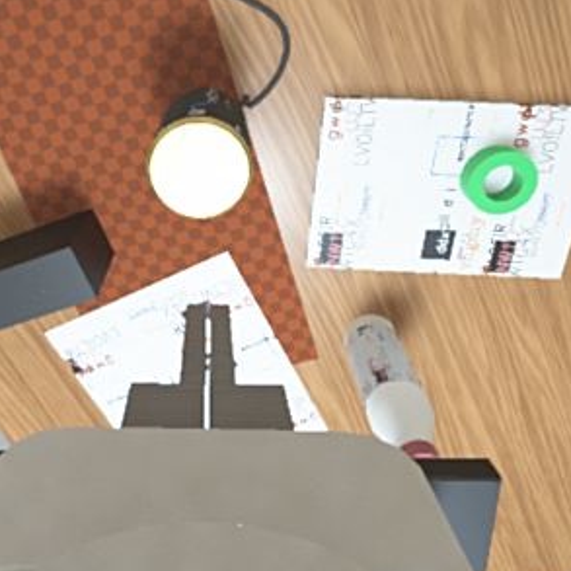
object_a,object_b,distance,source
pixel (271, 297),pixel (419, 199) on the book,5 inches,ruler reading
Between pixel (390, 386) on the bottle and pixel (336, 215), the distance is 5 inches.
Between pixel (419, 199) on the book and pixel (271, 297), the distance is 5 inches.
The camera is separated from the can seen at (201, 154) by 11 inches.
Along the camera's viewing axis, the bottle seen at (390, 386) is 15 inches out.
